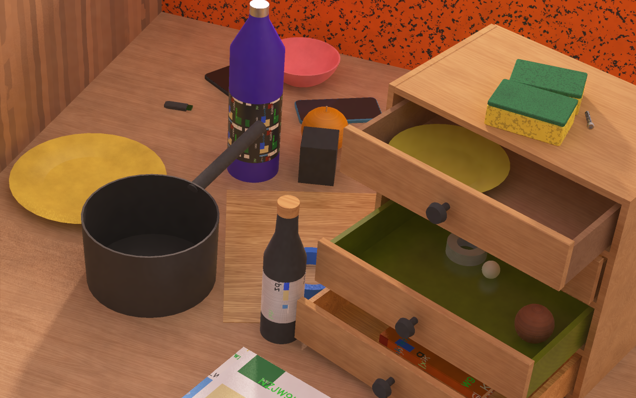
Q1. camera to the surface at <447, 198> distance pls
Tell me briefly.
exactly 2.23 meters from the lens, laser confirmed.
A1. The depth of the surface at <447, 198> is 2.23 meters.

